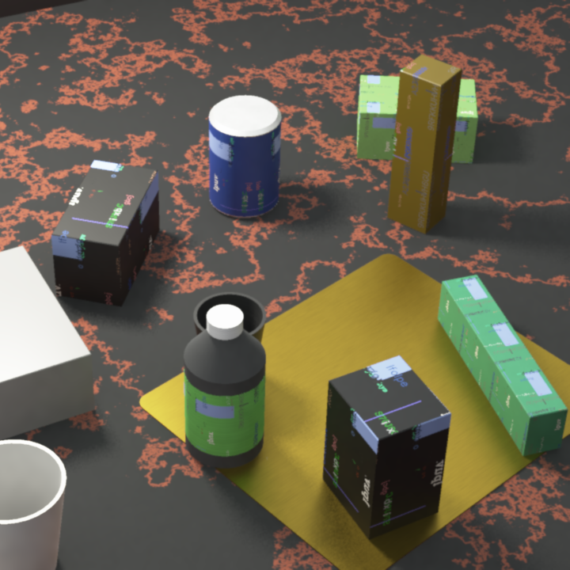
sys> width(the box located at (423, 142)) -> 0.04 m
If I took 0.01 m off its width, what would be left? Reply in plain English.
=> It works out to 0.03 m.
